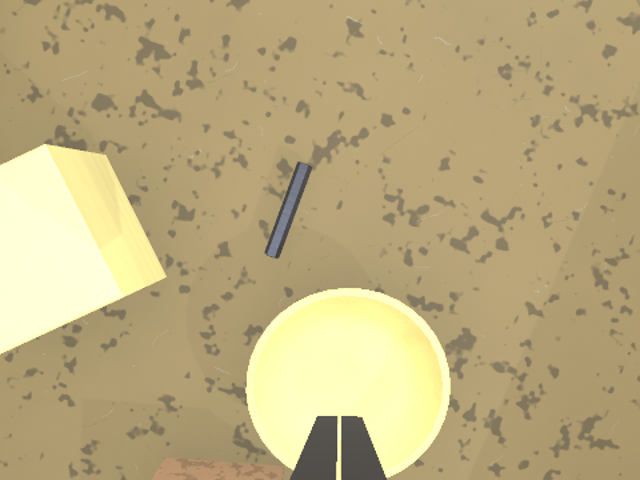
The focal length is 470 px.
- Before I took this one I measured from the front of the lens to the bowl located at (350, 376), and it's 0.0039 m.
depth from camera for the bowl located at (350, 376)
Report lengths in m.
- It looks closer to 0.196 m, so I'd double-check that 0.0039 m.
